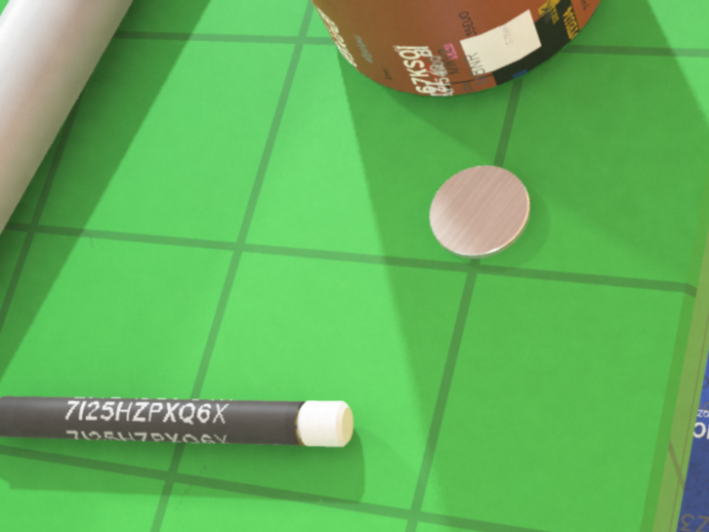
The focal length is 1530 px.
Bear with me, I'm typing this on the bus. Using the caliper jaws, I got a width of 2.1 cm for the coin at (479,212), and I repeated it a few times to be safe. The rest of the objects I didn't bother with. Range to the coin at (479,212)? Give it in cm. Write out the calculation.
True size ≈ 2.1 cm (from the question)
Endpoints: (430, 212), (529, 212)
Size in the image = 529 − 430 = 99 px
Depth = focal length × true size / size in the image = 1530 × 2.1 / 99 = 32.5 cm
